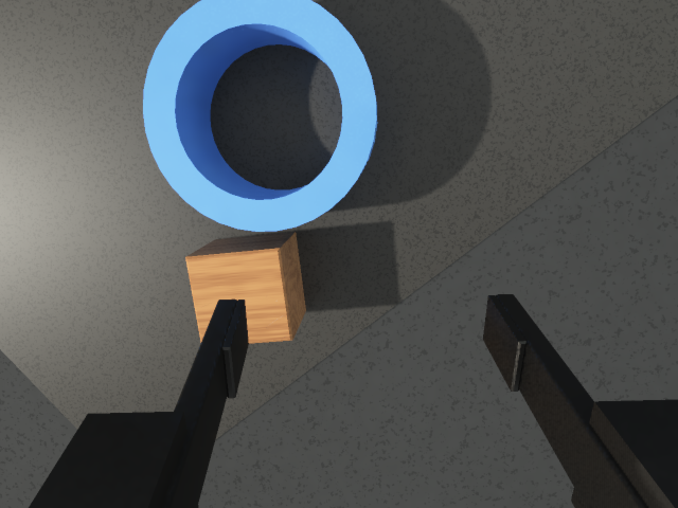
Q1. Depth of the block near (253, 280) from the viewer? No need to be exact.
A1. 24 cm.

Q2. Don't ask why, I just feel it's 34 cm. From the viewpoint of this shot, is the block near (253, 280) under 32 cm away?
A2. Yep.

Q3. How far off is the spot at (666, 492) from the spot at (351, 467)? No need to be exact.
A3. 27 cm.

